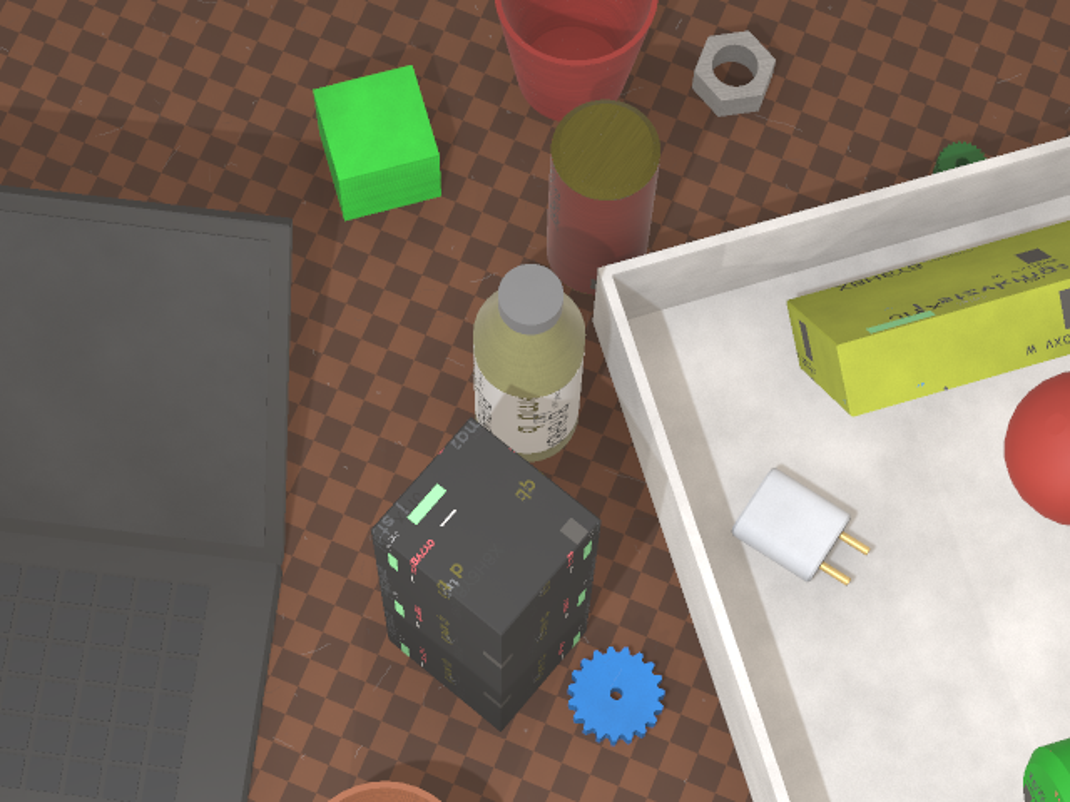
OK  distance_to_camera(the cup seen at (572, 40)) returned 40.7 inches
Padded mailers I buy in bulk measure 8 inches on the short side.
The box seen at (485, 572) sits 32.1 inches from the camera.
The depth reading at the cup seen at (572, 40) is 40.7 inches.
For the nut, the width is 1.1 inches.
